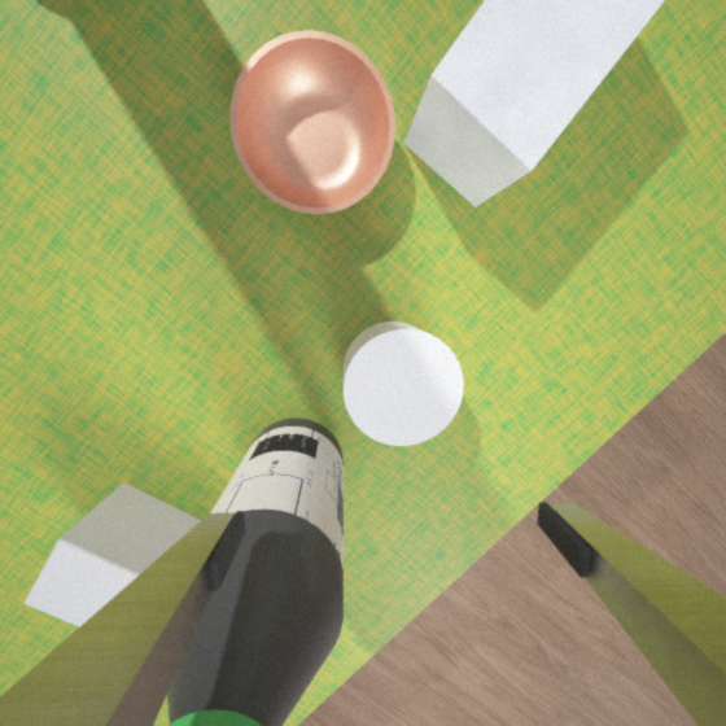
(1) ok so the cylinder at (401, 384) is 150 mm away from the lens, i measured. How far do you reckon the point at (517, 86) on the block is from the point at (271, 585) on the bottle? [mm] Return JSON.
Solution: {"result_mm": 173}
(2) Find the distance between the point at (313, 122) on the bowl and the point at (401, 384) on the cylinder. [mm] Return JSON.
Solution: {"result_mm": 128}
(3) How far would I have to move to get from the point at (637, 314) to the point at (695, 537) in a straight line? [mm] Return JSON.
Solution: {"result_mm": 1233}
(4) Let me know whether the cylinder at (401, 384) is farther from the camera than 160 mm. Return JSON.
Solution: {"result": false}
